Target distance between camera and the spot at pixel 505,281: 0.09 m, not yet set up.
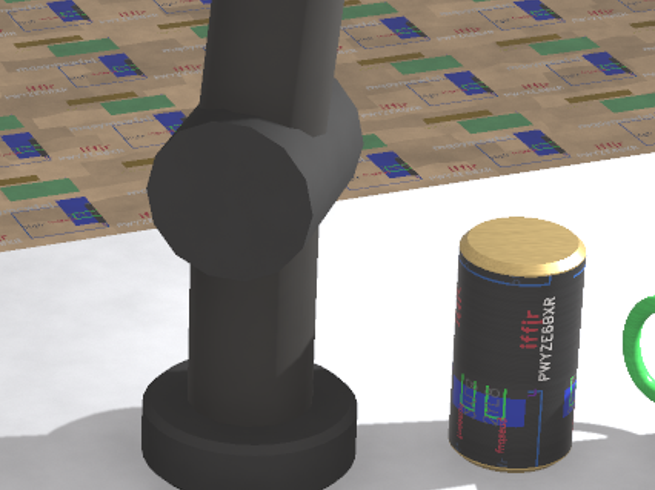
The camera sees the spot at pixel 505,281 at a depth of 1.74 m.
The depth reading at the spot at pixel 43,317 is 1.94 m.
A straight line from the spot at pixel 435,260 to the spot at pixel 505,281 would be 0.28 m long.
